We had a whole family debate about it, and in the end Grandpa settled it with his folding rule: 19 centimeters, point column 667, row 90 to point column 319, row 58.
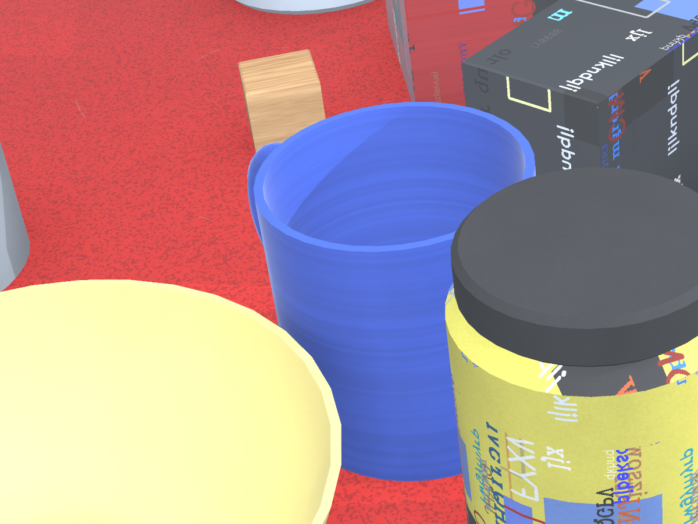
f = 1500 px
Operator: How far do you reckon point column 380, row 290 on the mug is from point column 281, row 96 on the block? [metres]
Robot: ~0.186 m
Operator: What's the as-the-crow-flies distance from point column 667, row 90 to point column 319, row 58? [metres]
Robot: 0.19 m
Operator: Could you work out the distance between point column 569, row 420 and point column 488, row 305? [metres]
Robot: ~0.027 m
